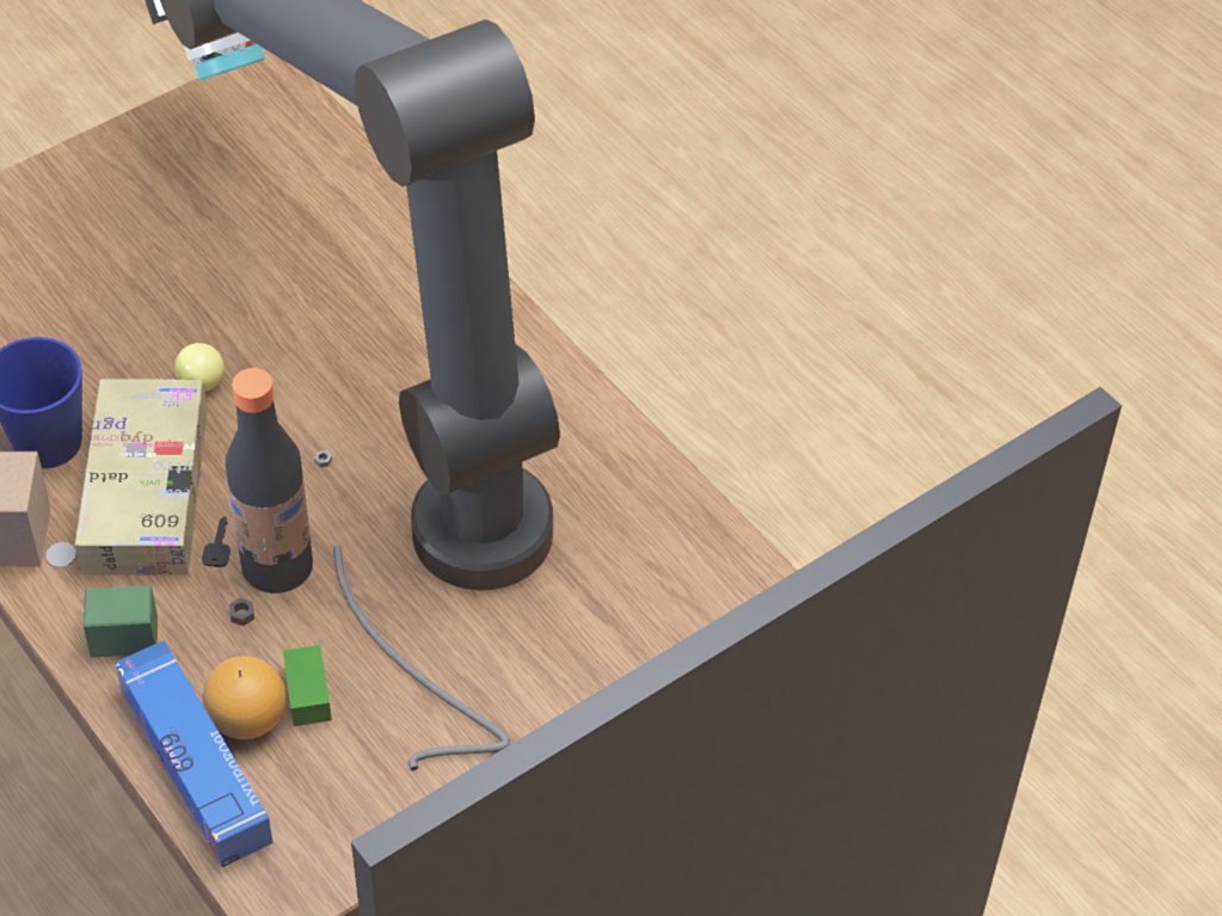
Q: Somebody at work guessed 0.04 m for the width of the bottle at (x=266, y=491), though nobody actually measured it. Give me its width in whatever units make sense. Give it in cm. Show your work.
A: Depth ≈ 200.8 cm
Edges: (228, 486), (302, 475)
Size in pixels = √((302 − 228)² + (486 − 475)²) = 75 px
Focal length ≈ 2560 px
Real size = depth × size in pixels / focal length = 200.8 × 75 / 2560 = 5.9 cm
